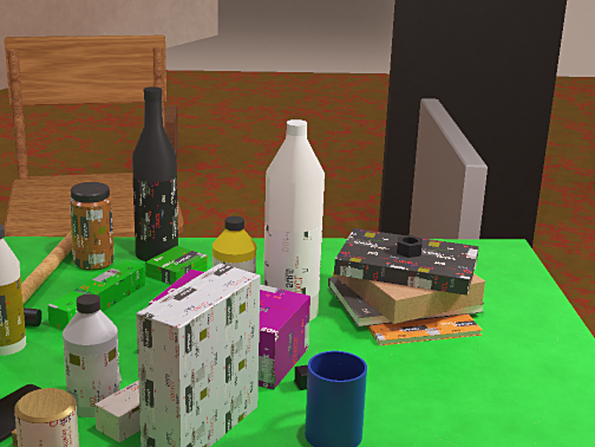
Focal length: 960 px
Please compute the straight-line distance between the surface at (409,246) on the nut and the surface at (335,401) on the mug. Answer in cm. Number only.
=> 40.4
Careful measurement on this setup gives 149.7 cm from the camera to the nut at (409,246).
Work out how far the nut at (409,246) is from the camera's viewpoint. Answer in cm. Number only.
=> 149.7
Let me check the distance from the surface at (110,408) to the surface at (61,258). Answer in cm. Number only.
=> 51.7
